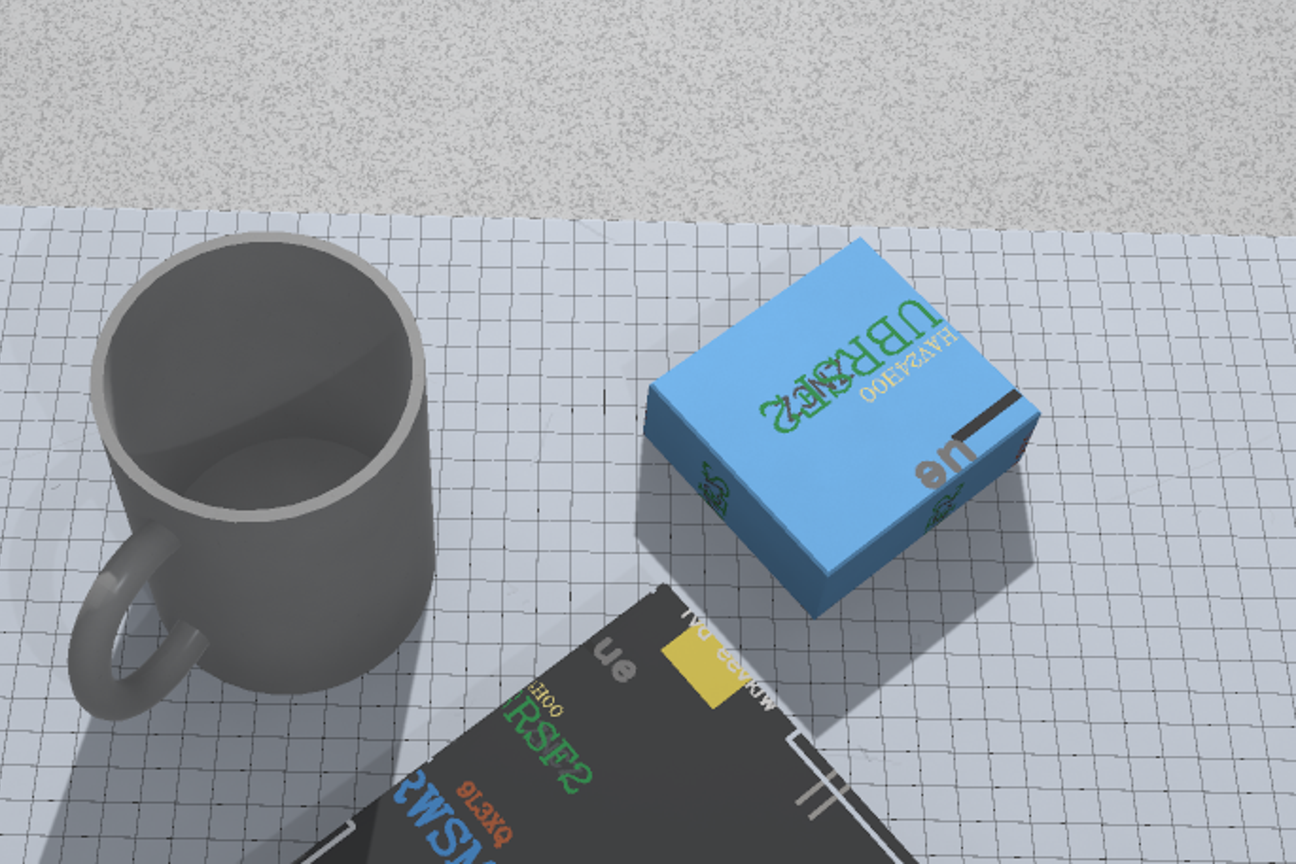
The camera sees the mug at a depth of 60.3 cm.
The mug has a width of 7.7 cm.
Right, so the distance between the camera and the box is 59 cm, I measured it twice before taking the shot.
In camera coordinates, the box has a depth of 59 cm.
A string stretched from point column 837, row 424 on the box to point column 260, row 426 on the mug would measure 15.8 cm.
